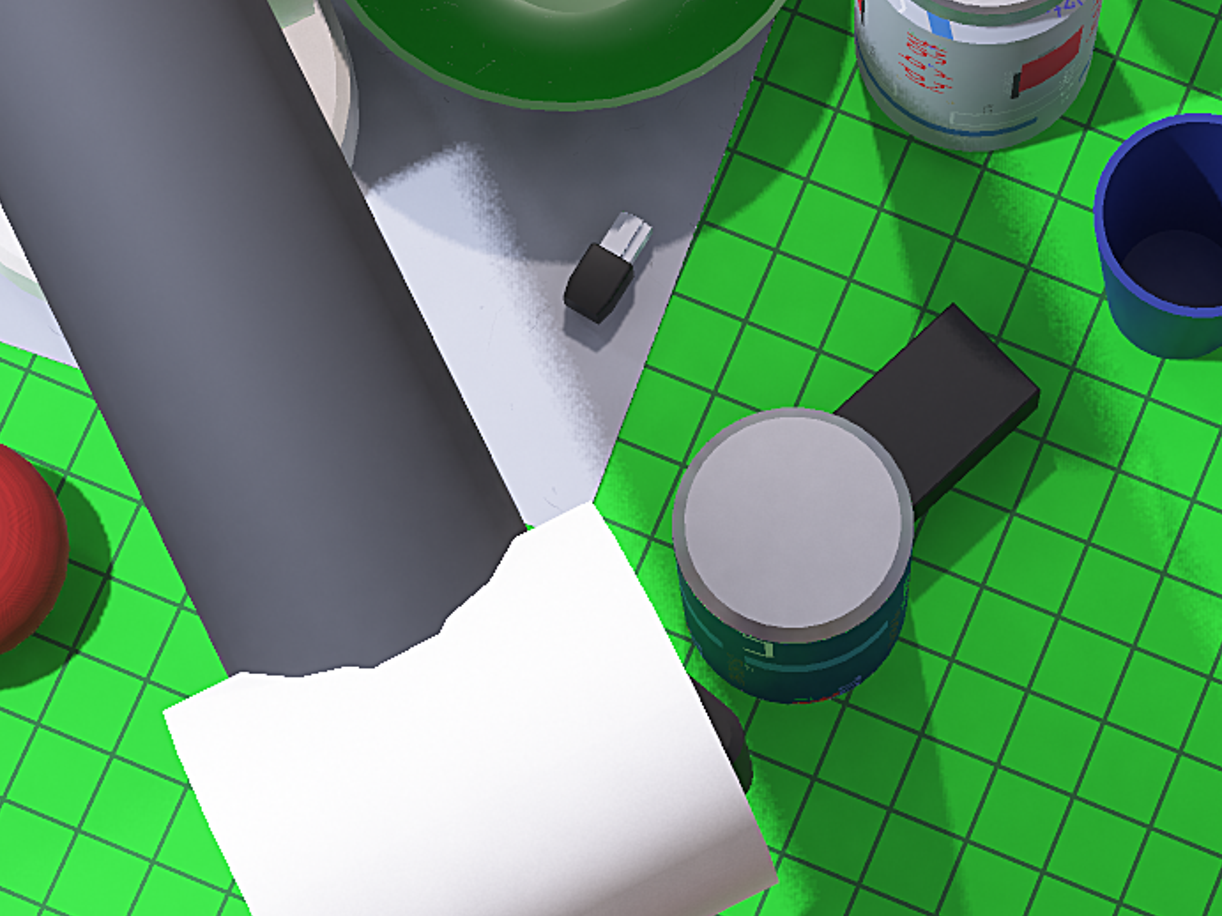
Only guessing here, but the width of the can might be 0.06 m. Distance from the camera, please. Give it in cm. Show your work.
Real size ≈ 7.1 cm
Endpoints: (676, 556), (911, 556)
Size in pixels = 911 − 676 = 235 px
Focal length ≈ 4190 px
Depth = focal length × real size ÷ size in pixels = 4190 × 7.1 ÷ 235 = 126.6 cm
